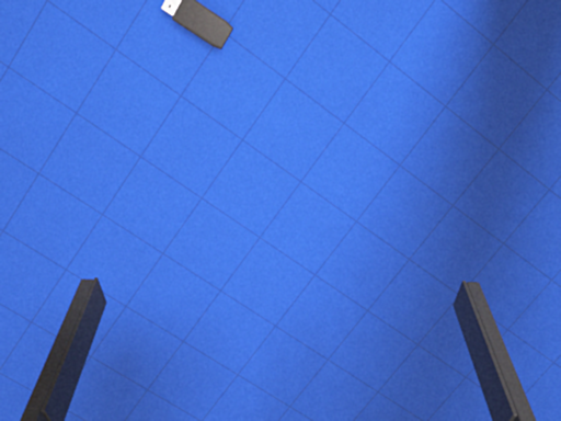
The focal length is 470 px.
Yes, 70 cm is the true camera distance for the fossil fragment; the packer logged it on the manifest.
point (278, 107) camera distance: 33 cm.
